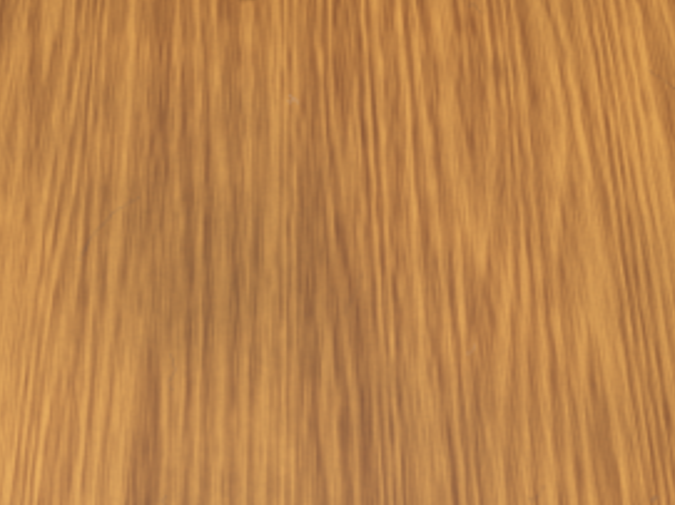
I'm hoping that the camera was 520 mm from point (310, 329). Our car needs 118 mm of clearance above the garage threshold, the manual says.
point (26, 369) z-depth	227 mm
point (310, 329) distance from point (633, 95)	103 mm
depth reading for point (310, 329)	244 mm
